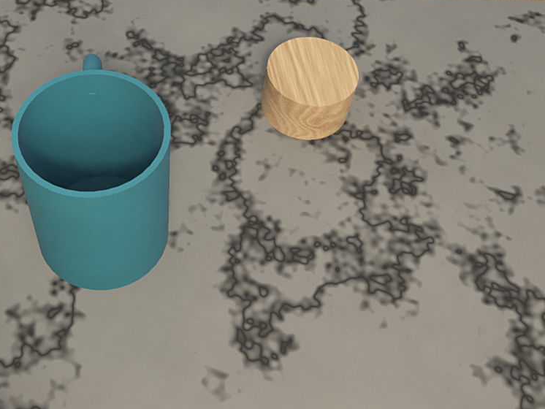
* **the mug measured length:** 0.119 m
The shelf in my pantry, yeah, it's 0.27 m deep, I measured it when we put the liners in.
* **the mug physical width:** 0.07 m
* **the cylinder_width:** 0.054 m
